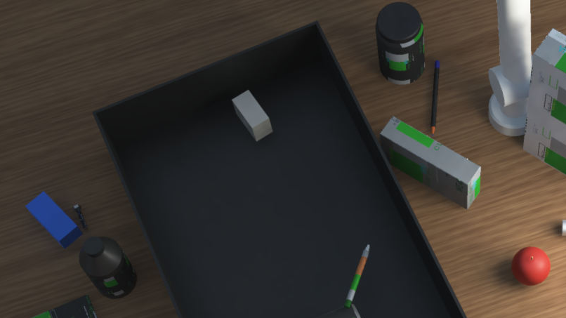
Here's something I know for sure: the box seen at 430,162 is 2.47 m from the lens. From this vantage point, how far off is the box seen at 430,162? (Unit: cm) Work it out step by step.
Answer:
Distance ≈ 247.0 cm (from the question)
Answer: 247.0 cm
